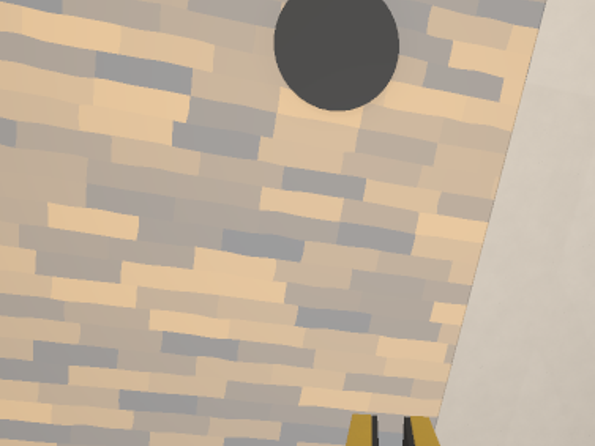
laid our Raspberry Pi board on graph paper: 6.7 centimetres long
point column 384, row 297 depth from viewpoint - 45 centimetres
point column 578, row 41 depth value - 127 centimetres
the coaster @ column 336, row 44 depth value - 39 centimetres
